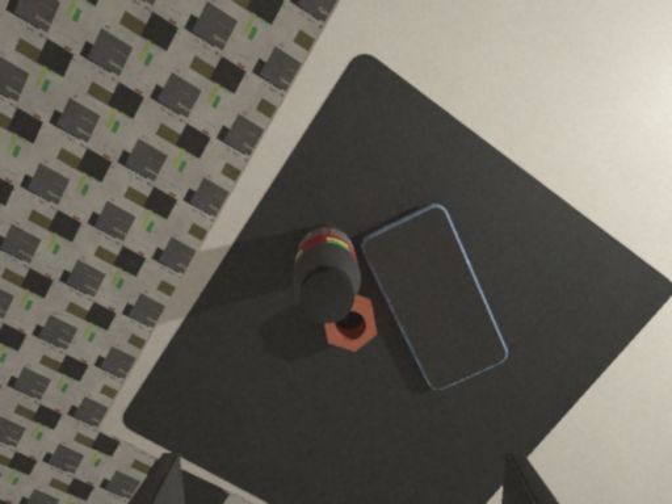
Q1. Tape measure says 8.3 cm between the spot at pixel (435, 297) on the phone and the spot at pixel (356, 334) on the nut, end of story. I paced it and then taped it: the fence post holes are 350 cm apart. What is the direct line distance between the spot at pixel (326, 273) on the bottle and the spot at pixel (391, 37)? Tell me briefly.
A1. Straight line: 22.1 cm.

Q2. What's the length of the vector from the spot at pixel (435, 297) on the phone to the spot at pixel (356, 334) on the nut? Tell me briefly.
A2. Using the given value, 8.3 cm.

